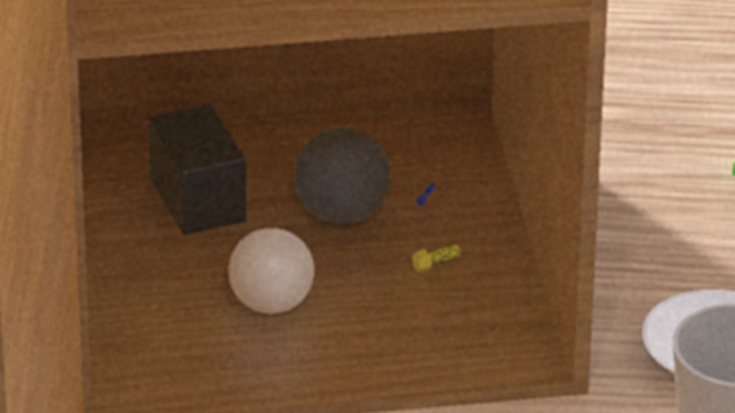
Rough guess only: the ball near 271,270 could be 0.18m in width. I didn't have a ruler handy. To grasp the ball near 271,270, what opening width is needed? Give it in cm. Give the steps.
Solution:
Distance from the camera ≈ 265.6 cm
Edges: (230, 270), (313, 270)
Apparent size = 313 - 230 = 83 px
Focal length ≈ 4000 px
Physical size = distance from the camera · apparent size / focal length = 265.6 · 83 / 4000 = 5.5 cm
